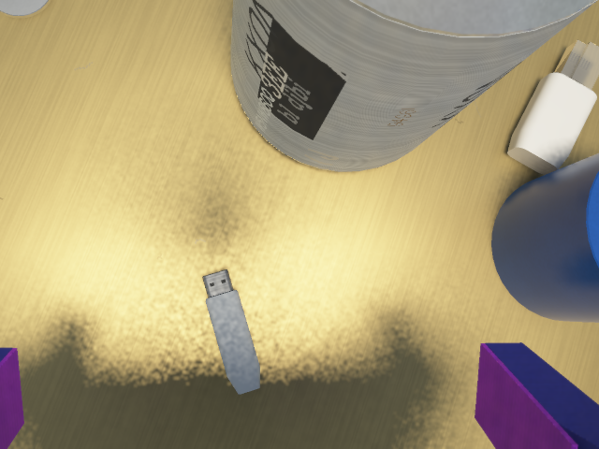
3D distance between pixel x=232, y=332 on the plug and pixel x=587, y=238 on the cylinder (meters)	0.1
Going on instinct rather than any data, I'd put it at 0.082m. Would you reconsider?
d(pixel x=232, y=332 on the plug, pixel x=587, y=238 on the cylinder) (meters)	0.1
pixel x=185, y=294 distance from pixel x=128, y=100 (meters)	0.066
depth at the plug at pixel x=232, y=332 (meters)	0.187
